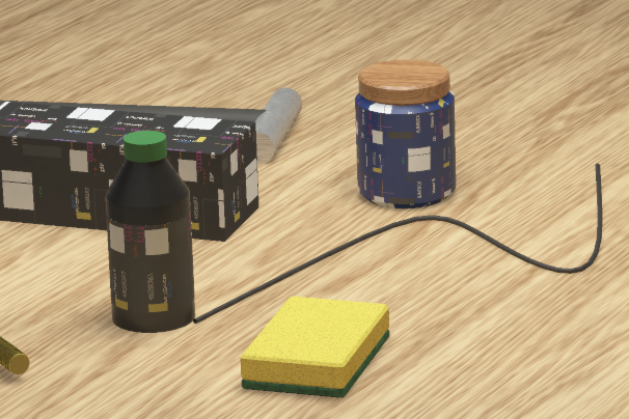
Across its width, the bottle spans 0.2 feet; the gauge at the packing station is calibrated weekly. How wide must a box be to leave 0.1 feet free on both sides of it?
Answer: 0.4 feet
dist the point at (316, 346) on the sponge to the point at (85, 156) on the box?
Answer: ~1.2 feet
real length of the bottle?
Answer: ~0.5 feet
